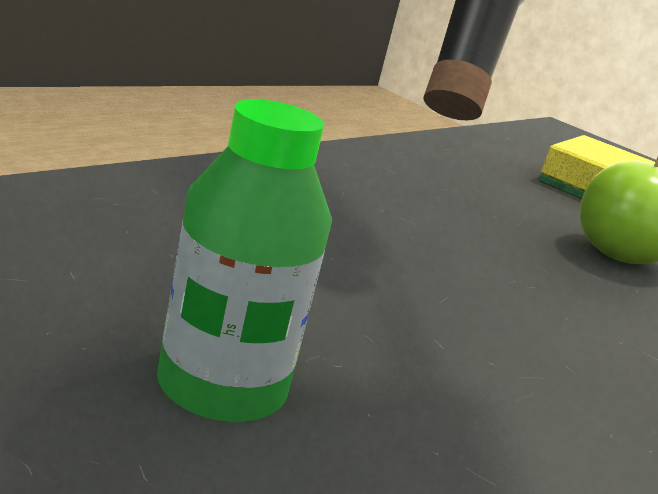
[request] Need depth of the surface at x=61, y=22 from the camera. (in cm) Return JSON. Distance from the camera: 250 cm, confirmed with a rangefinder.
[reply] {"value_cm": 250}
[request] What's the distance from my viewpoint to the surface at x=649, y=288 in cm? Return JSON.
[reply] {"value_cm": 45}
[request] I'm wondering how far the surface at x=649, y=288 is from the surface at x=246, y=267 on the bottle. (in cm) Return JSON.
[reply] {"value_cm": 29}
